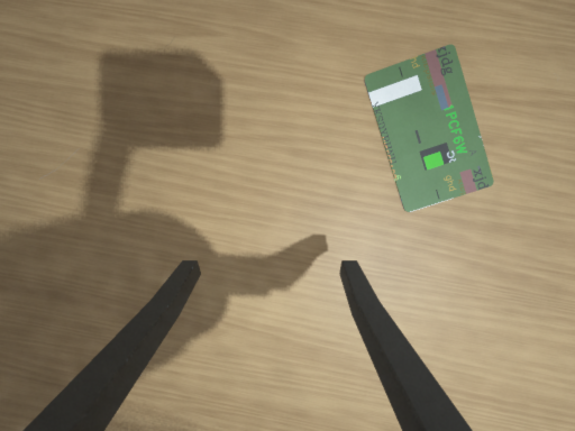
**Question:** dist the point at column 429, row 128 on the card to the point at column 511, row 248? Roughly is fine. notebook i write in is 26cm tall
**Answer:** 9cm.

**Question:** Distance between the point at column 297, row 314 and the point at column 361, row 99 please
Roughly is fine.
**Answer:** 14cm.

